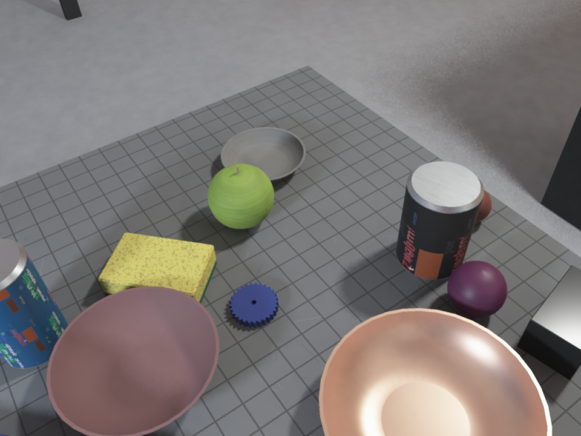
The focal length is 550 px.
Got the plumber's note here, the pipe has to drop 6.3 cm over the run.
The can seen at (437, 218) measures 7 cm across.
